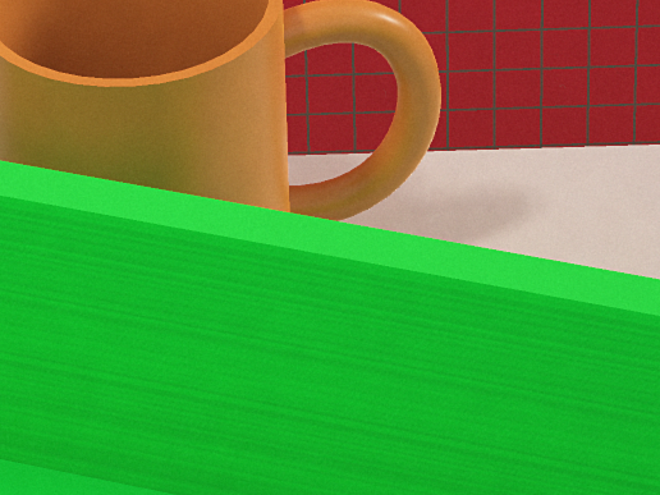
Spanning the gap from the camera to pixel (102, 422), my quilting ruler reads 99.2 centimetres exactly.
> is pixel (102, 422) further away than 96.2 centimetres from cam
yes
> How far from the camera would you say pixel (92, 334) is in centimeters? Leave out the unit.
97.7
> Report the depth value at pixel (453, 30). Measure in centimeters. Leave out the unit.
138.3
